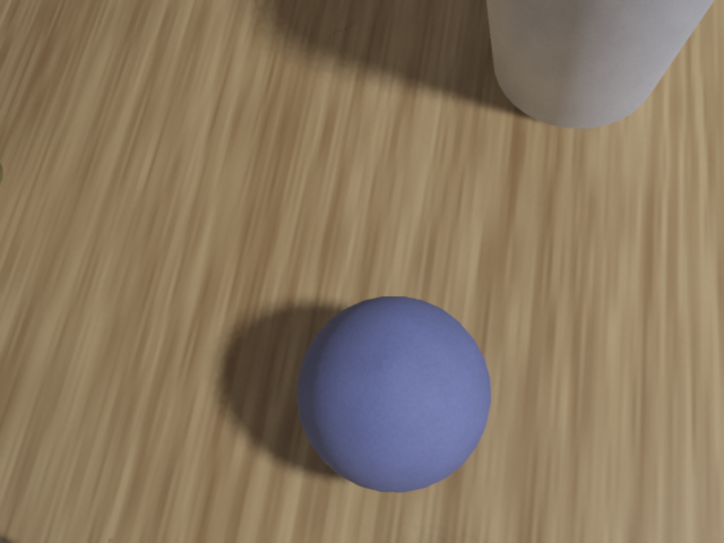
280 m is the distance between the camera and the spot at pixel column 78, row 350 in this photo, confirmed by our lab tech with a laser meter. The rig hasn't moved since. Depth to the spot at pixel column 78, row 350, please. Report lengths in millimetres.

It looks closer to 275 millimeters, so I'd double-check that 280 m.

